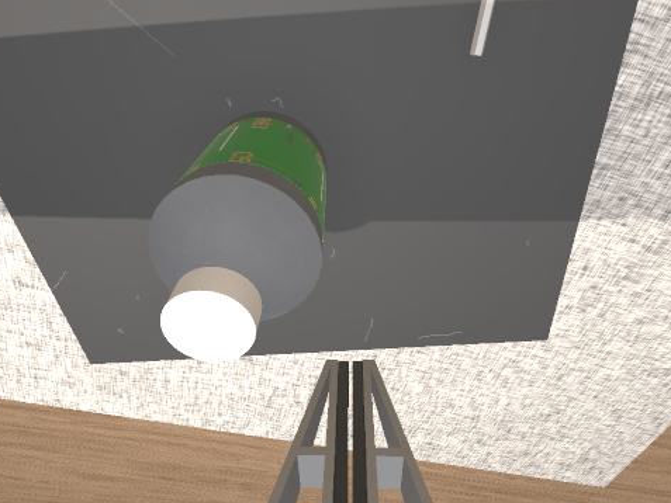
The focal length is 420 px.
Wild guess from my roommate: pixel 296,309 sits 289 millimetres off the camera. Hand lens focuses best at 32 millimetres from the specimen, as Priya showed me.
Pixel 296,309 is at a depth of 312 millimetres.
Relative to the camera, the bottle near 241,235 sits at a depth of 145 millimetres.
